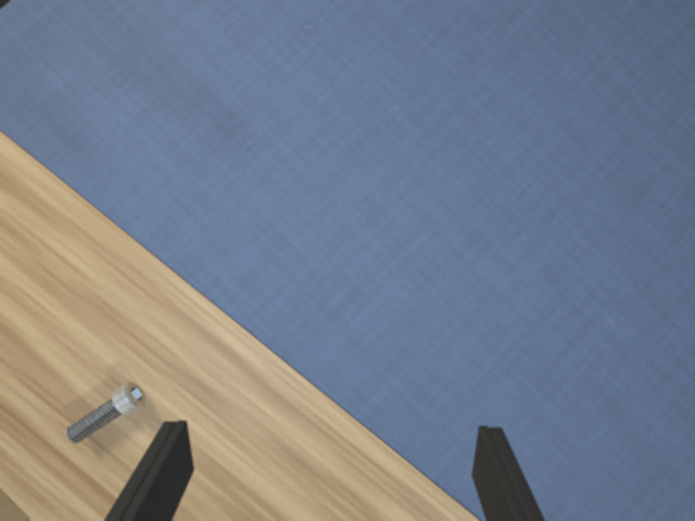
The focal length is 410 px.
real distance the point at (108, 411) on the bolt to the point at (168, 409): 0.028 metres
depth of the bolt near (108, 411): 0.205 metres
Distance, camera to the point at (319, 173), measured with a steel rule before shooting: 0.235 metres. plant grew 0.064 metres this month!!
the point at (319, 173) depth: 0.235 metres
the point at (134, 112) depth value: 0.232 metres
